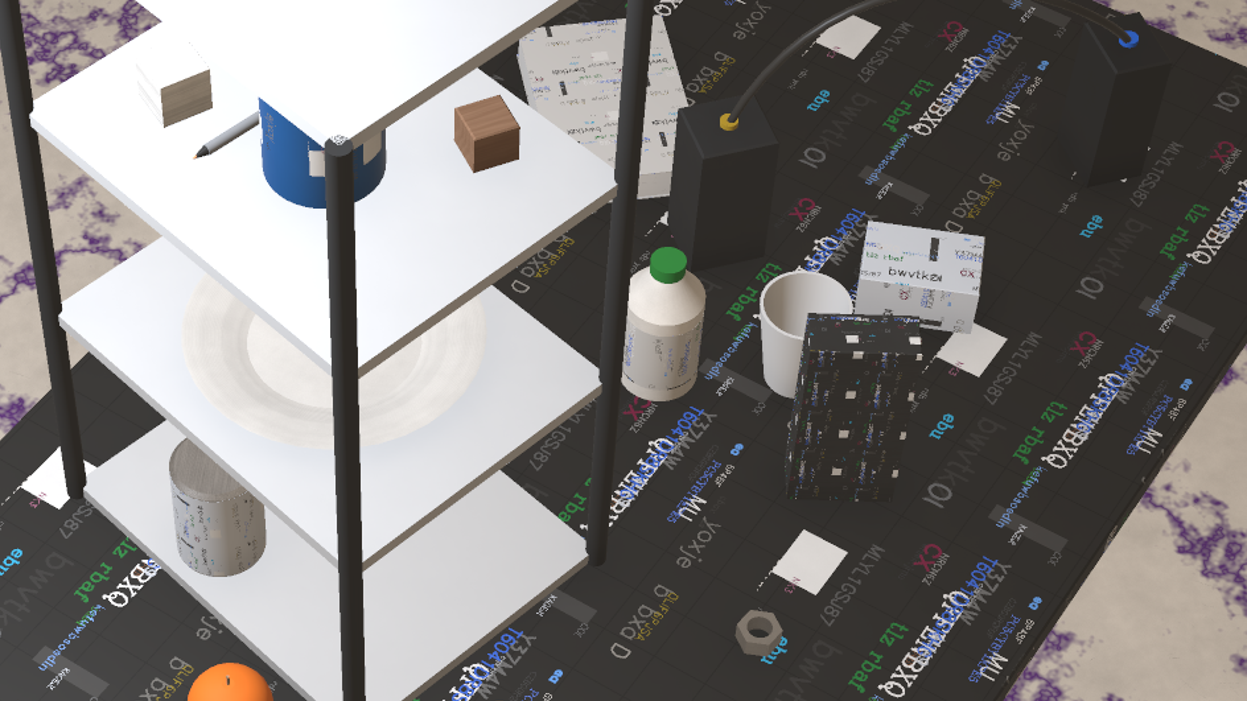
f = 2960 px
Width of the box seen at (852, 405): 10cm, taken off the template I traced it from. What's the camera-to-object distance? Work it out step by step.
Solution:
True size ≈ 10.0 cm, as given
Opposite edges: (794, 397), (909, 416)
Size in pixels = sqrt((909 - 794)^2 + (416 - 397)^2) = 117 px
Depth = focal length * true size / size in pixels = 2960 * 10.0 / 117 = 253.0 cm
